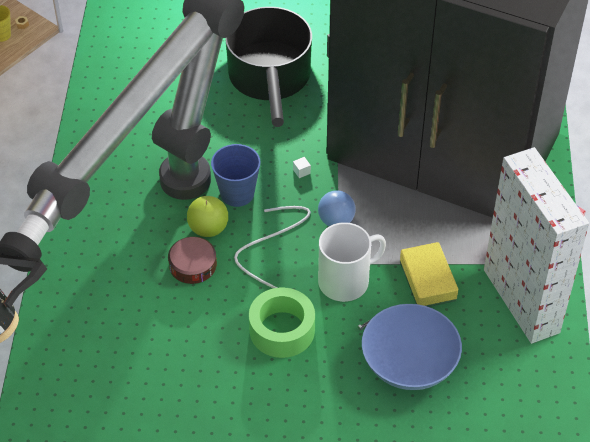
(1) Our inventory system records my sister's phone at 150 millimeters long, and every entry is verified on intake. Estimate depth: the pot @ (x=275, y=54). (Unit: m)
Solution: 2.77m
